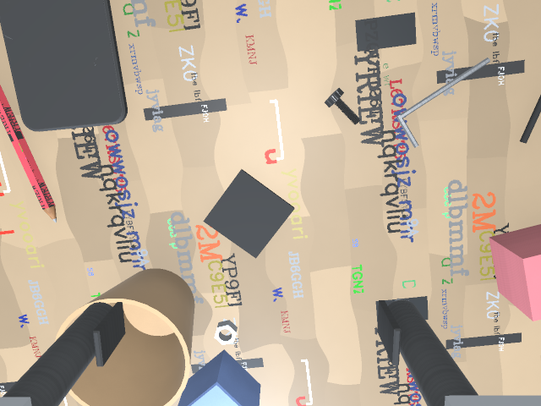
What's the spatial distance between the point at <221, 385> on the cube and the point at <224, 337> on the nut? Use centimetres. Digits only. 4.1
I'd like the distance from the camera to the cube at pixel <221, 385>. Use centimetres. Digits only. 30.9
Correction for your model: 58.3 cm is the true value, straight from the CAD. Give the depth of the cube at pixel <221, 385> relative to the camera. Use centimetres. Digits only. 58.3
